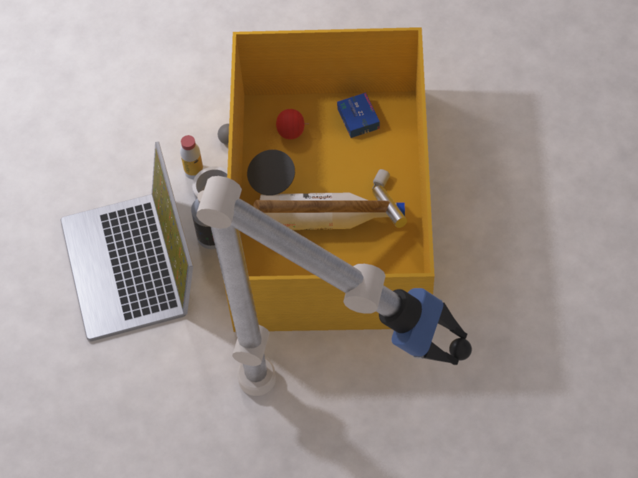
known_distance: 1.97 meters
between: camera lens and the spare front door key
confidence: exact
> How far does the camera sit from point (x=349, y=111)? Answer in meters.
3.02 meters
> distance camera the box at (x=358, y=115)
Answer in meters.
3.02 meters
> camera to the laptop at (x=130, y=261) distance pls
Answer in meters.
2.87 meters
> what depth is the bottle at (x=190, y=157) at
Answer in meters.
2.91 meters
